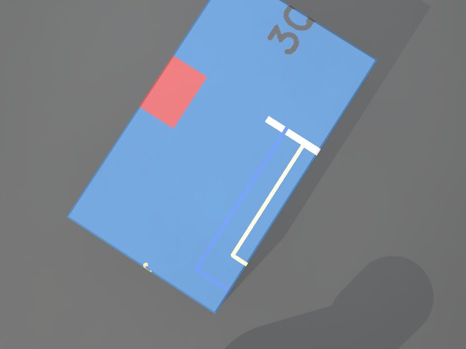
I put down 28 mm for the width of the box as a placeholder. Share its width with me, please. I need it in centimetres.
Roughly 7.1 centimeters

